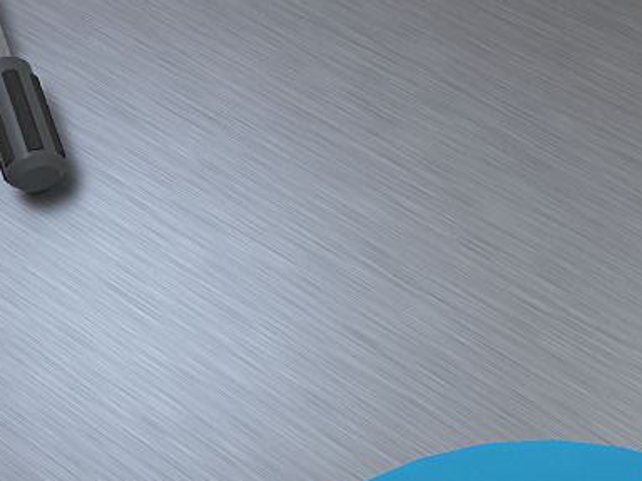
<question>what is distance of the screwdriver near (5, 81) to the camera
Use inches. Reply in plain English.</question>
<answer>16.9 inches or so.</answer>
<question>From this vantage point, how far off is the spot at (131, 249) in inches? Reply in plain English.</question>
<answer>16.6 inches or so.</answer>
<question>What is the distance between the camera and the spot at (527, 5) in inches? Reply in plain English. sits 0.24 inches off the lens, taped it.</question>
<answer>I think there's been a mix-up: it looks like 17.6 inches, not 0.24 inches.</answer>
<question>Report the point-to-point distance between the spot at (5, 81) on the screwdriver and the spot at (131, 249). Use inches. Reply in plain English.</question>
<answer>3.1 inches</answer>
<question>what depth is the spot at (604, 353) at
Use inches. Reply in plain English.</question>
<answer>About 15.2 inches from the camera.</answer>
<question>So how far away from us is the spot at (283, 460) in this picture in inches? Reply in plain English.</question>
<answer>Around 15 inches.</answer>
